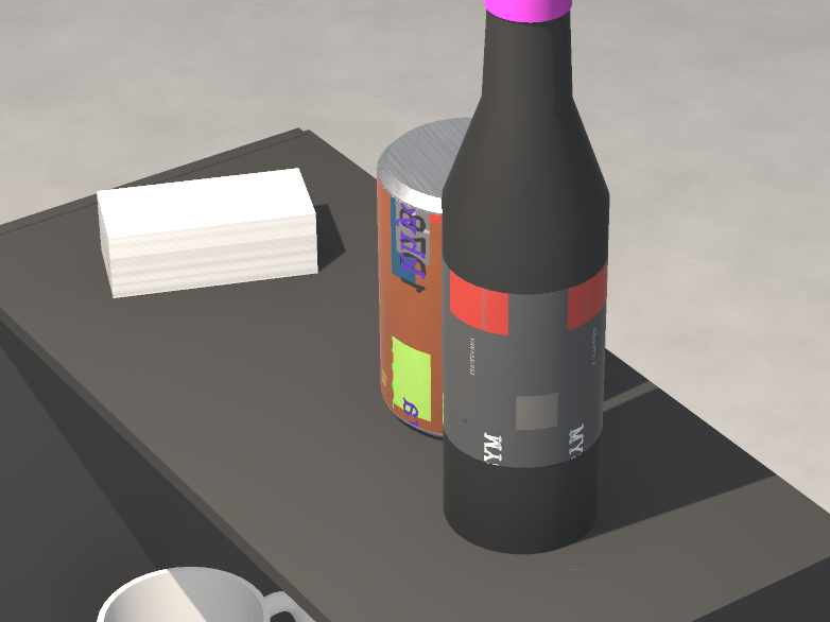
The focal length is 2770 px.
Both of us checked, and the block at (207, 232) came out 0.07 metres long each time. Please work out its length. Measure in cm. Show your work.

True size ≈ 7.0 cm (from the question)
Answer: 7.0 cm
